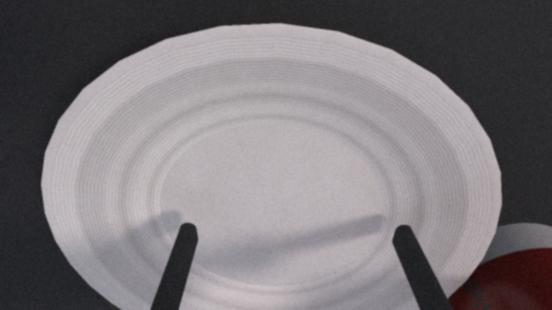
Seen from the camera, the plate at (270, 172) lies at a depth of 136 mm.
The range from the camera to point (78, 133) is 108 mm.
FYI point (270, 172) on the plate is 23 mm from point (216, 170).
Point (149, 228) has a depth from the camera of 151 mm.
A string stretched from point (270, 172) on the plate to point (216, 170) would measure 23 mm.
